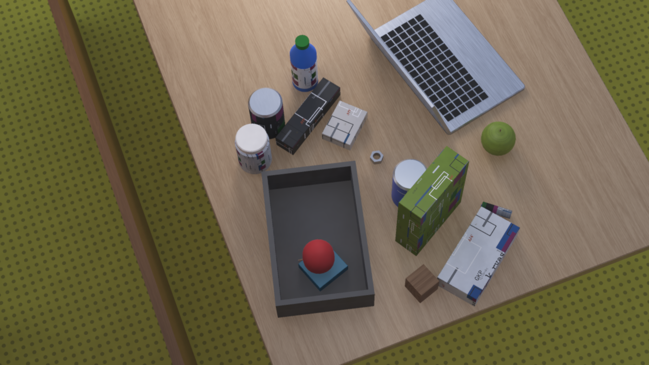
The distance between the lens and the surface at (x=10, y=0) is 3.55 metres.
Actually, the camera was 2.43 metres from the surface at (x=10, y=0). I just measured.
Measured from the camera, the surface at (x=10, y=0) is 2.43 metres away.
